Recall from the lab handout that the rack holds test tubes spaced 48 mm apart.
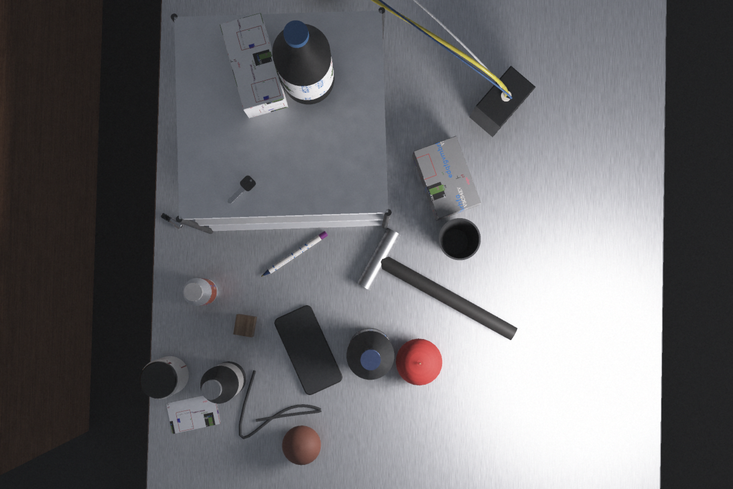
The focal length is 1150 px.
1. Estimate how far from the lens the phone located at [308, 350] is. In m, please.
approximately 2 meters
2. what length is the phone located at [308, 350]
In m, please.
approximately 0.15 meters
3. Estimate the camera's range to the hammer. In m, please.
approximately 1.98 meters
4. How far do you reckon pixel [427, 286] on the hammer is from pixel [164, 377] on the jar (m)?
approximately 0.47 meters
